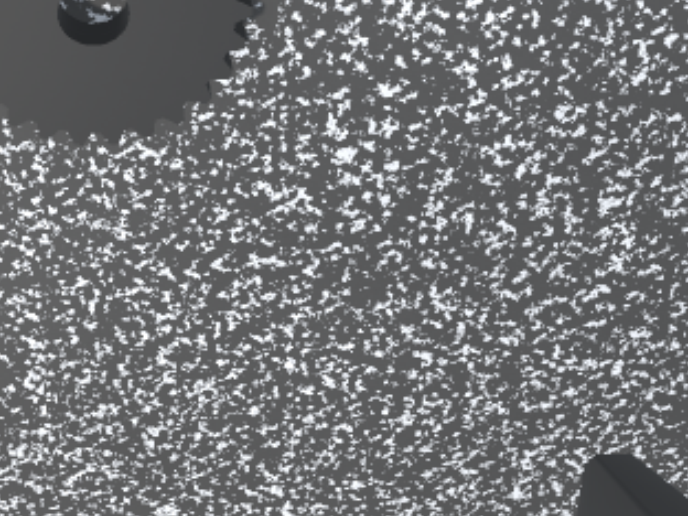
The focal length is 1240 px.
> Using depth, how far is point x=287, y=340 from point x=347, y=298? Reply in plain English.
Roughly 1.5 cm in a straight line.
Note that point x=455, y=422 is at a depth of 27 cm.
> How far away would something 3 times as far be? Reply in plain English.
Going by the figure you gave, it's 81 cm.
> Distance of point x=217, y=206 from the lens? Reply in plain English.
The camera is 22.4 cm from point x=217, y=206.
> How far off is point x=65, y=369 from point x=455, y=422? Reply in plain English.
8.3 cm
